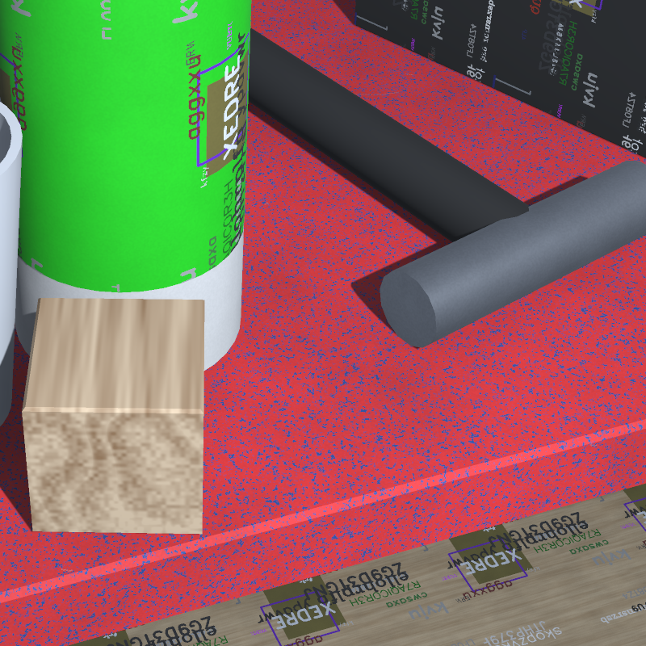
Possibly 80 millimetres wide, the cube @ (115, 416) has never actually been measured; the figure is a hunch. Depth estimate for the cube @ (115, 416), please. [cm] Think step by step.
Actual span: about 4.8 cm
Edge pixels: (22, 414), (203, 416)
Span in pixels = sqrt((203 - 22)^2 + (416 - 414)^2) = 181 px
Focal length: about 1510 px
Depth = focal length * actual span / span in pixels = 1510 * 4.8 / 181 = 40.0 cm
